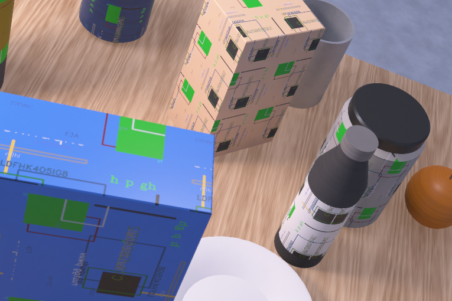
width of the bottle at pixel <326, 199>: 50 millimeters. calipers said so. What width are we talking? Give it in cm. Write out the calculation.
Physical size ≈ 5.0 cm (given)
Answer: 5.0 cm
